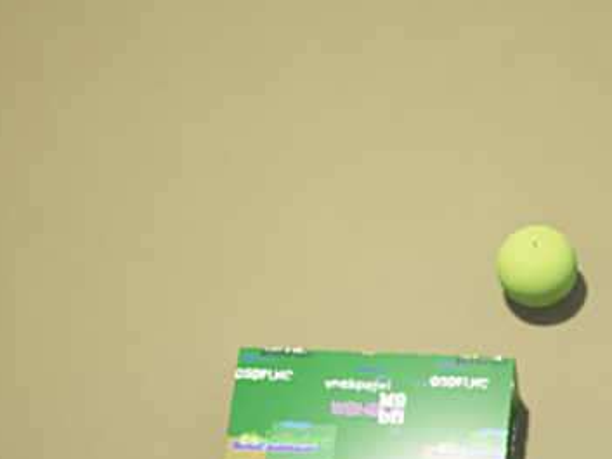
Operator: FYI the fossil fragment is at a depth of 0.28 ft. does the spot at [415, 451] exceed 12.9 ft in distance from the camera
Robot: no
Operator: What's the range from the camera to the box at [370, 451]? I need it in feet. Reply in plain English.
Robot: About 10.3 ft.
